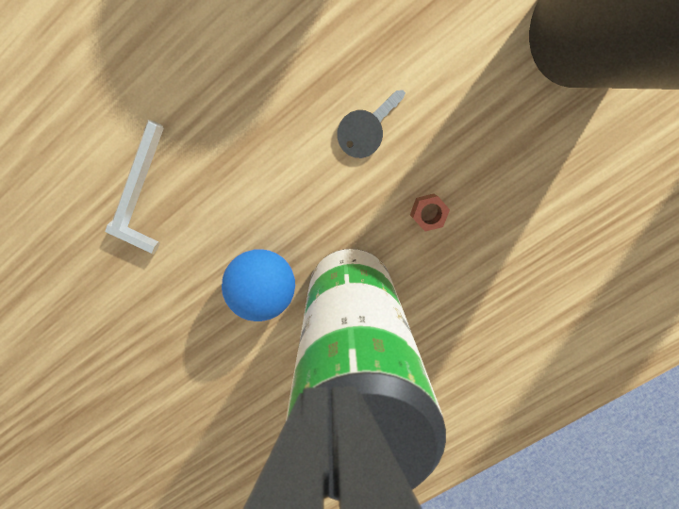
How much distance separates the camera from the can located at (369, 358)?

0.12 m

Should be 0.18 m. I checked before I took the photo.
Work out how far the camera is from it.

0.18 m

